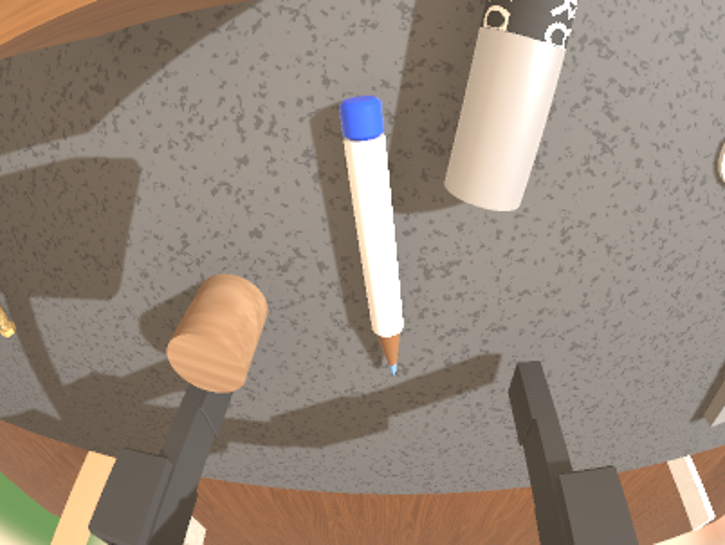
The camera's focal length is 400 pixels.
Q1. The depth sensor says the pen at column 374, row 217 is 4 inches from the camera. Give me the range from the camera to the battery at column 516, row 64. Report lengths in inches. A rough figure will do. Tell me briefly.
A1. The camera is 3 inches from the battery at column 516, row 64.

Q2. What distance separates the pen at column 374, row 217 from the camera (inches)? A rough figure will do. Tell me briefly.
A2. It's 4 inches, as stated.

